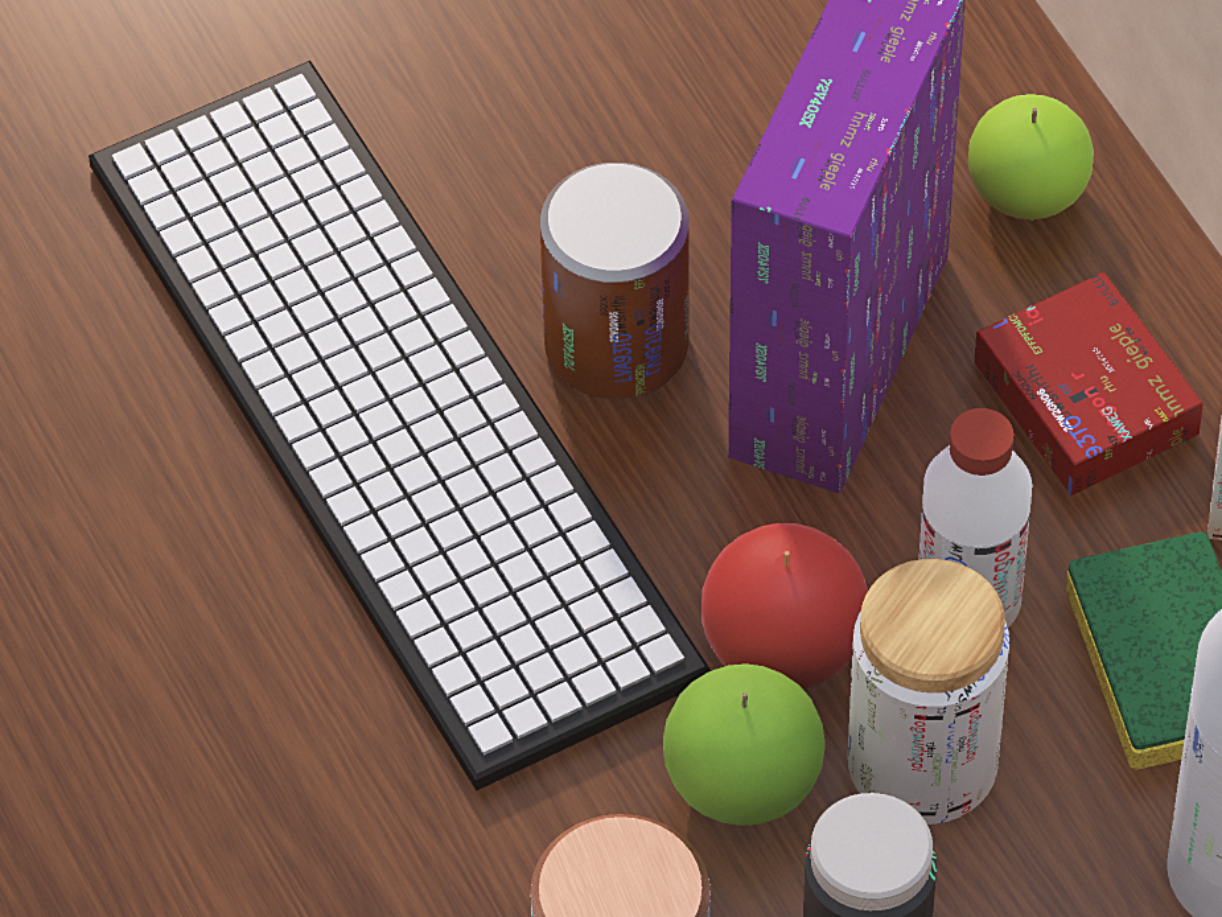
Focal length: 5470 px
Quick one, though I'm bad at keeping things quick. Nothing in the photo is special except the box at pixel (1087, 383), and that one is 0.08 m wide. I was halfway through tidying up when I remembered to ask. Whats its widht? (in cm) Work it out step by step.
True size = 8.0 cm (your figure)
Answer: 8.0 cm
